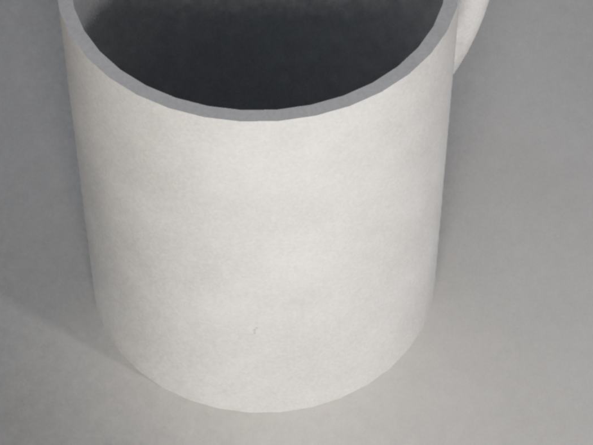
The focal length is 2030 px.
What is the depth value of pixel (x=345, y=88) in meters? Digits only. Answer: 0.491
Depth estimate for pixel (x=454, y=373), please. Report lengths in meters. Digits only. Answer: 0.473
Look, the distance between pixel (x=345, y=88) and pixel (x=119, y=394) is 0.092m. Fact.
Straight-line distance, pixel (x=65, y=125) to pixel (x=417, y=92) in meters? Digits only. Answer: 0.144
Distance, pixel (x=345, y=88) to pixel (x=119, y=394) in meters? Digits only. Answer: 0.092
